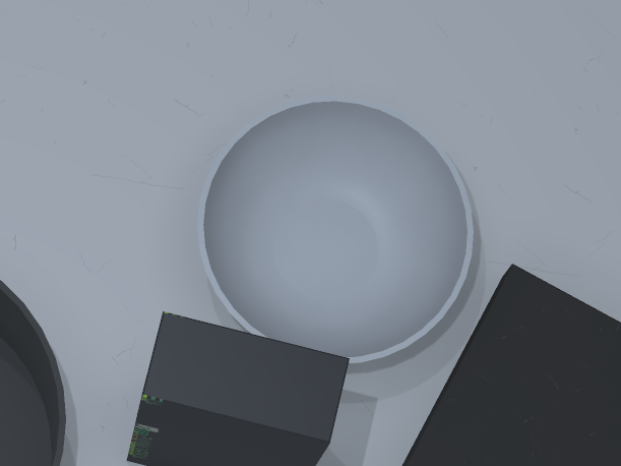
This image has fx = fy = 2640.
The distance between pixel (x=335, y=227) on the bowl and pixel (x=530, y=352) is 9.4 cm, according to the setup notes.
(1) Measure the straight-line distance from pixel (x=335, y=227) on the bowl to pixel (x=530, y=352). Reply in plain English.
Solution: Going straight from pixel (x=335, y=227) on the bowl to pixel (x=530, y=352) covers 9.4 cm.
